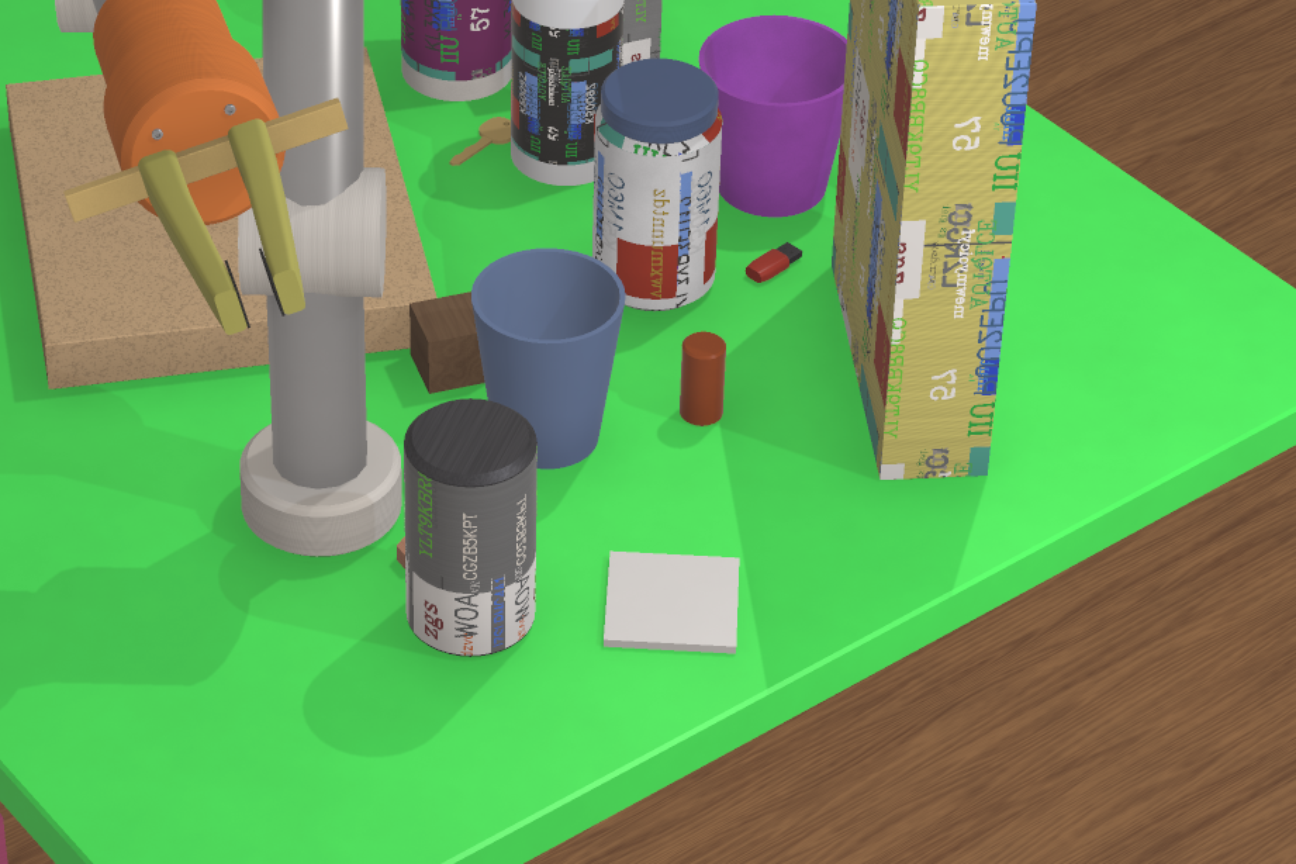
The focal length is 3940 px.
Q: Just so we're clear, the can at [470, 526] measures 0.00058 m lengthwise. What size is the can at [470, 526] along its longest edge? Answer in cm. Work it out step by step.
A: 0.00058 m can't be right, so I'll go by the picture.
Depth ≈ 197.7 cm
Opposite edges: (470, 398), (470, 656)
Size in pixels = 656 - 398 = 258 px
Real size = depth * size in pixels / focal length = 197.7 * 258 / 3940 = 12.9 cm
